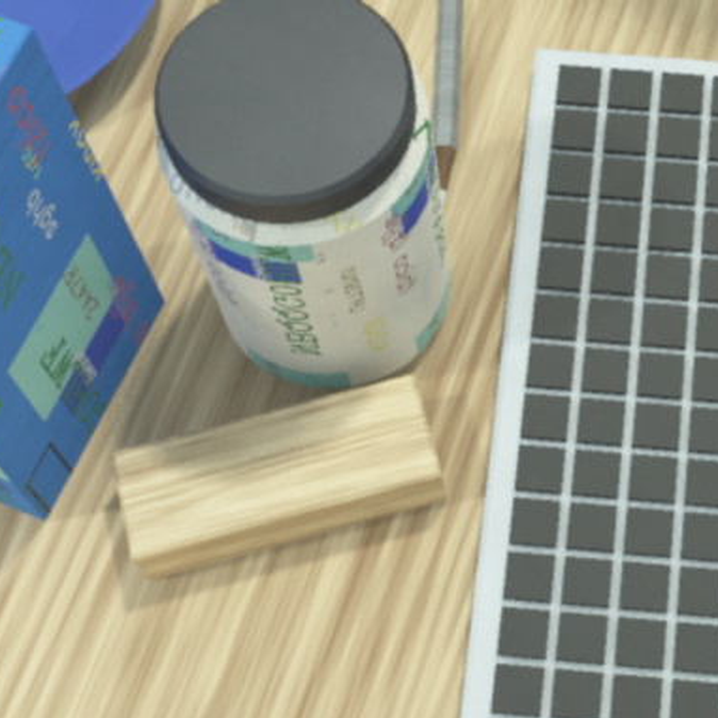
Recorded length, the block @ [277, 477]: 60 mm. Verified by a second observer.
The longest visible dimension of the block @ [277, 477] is 60 mm.
